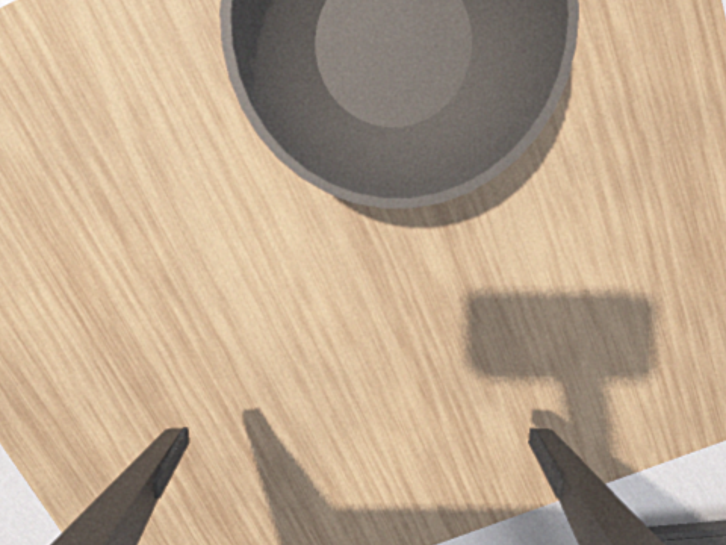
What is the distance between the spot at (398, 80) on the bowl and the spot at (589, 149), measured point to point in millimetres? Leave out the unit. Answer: 73
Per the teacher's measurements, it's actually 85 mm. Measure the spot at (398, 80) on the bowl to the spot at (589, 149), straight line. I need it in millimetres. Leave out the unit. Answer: 85
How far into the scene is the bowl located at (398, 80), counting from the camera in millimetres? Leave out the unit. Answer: 223
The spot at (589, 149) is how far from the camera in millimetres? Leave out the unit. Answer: 234
